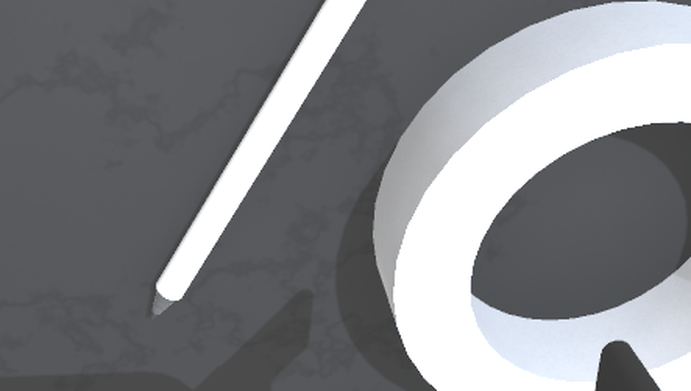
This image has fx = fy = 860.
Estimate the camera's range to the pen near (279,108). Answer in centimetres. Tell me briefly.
Maybe 18.8 centimetres.
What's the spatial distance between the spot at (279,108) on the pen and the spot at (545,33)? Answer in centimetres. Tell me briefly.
It comes to 6 centimetres.
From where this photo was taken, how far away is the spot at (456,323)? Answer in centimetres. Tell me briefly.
That's 20.9 centimetres.
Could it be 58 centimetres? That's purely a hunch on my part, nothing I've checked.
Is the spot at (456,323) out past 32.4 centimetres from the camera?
Nope
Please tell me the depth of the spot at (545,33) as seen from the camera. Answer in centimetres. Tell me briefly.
Roughly 19.1 centimetres.
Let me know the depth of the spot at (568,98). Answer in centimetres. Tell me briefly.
Roughly 18 centimetres.
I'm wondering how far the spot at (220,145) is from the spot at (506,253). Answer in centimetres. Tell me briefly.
About 8.3 centimetres.
